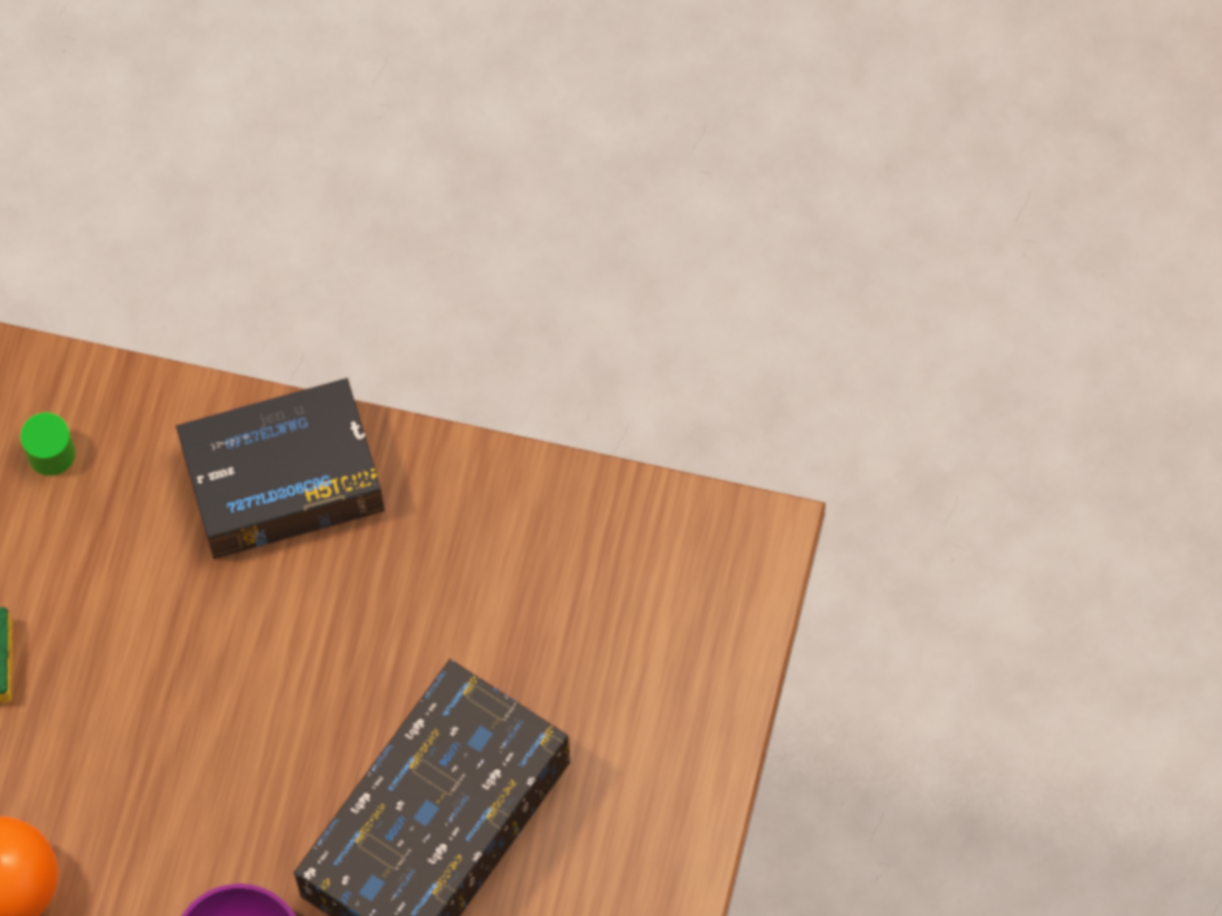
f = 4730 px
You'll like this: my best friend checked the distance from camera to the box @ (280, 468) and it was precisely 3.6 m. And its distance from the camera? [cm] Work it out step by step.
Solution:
Distance ≈ 360.0 cm, as given
Answer: 360.0 cm
